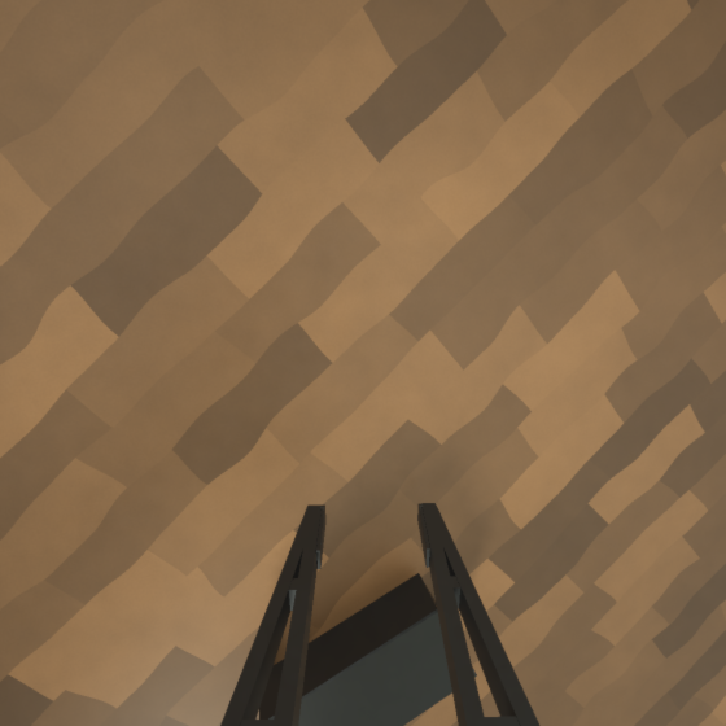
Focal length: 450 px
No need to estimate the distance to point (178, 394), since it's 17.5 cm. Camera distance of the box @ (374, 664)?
19.1 cm
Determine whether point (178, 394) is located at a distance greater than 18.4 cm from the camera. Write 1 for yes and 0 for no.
0
